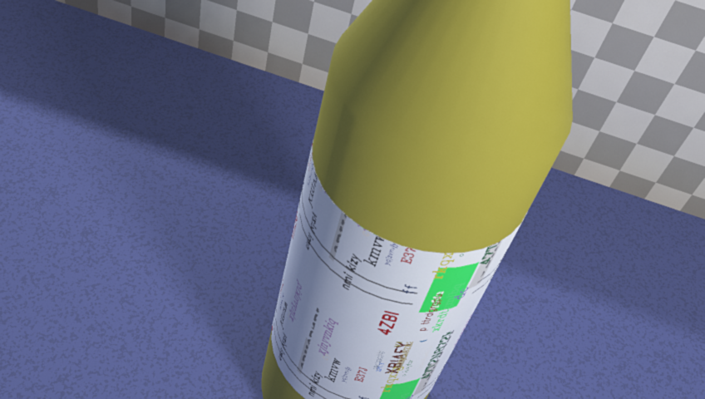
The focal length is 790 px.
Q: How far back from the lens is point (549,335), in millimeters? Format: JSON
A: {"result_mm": 420}
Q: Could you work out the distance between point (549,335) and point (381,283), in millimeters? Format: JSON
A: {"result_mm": 195}
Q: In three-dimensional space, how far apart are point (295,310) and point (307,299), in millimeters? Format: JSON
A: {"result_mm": 14}
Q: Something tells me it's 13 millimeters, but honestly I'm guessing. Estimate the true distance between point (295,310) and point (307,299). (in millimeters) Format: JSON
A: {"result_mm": 14}
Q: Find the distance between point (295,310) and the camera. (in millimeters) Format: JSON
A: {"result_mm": 298}
